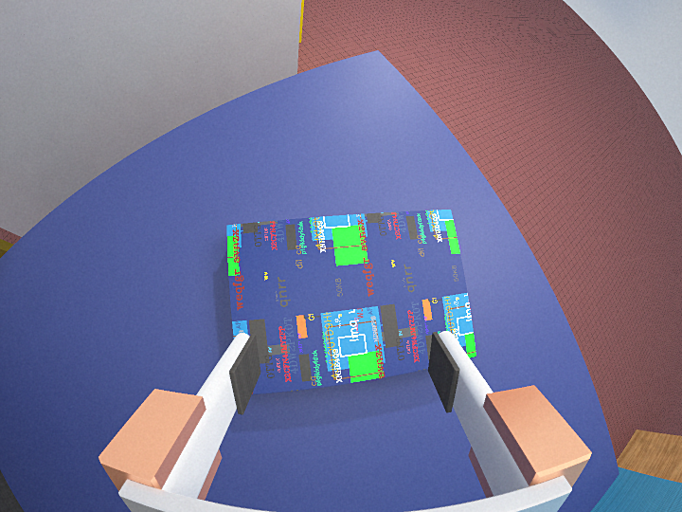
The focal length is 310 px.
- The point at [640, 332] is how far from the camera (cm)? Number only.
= 126.2
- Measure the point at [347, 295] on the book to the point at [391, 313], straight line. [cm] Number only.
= 4.2
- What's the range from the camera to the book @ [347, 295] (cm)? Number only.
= 26.1
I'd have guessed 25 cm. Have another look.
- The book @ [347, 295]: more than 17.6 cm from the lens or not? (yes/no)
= Yes.
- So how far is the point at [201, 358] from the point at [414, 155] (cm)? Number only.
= 30.5
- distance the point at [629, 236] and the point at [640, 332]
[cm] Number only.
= 61.8
